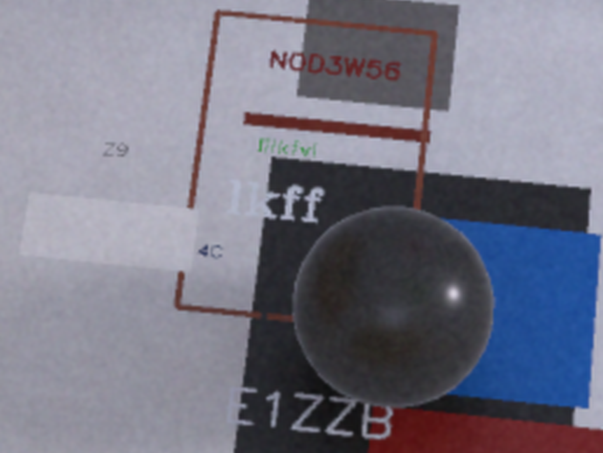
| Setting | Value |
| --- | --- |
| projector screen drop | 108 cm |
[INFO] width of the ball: 6 cm.
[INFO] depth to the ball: 124 cm.
